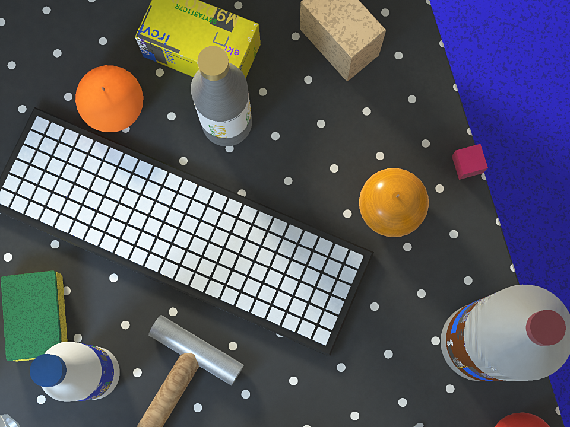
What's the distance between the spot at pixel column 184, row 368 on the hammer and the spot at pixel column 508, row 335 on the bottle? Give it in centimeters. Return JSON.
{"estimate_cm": 39.4}
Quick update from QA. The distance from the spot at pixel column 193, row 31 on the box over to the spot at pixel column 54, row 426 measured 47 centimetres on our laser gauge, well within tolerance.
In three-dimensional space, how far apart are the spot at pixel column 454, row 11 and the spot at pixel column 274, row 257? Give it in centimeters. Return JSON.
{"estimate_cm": 91.8}
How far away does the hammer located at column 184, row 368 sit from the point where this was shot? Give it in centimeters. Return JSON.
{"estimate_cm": 112}
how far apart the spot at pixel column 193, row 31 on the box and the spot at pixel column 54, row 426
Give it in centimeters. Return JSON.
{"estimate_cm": 47}
